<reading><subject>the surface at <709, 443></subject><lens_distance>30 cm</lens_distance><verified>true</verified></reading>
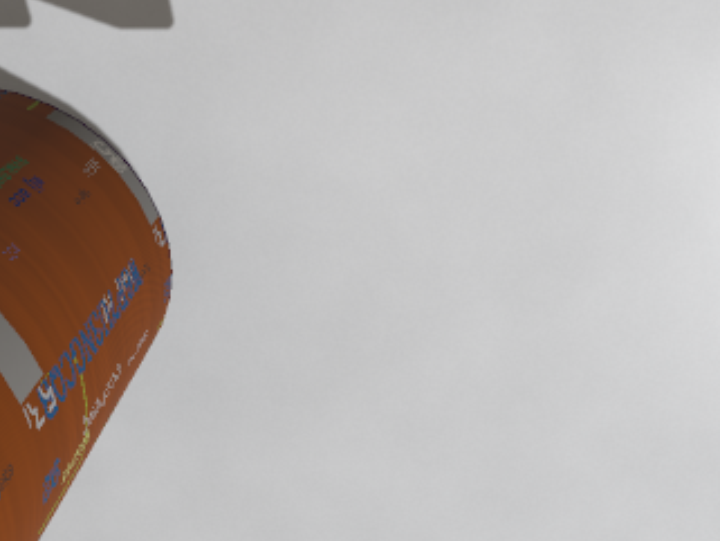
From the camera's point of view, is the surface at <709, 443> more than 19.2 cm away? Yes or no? Yes.
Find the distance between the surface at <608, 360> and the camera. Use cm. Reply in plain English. 29.2 cm.
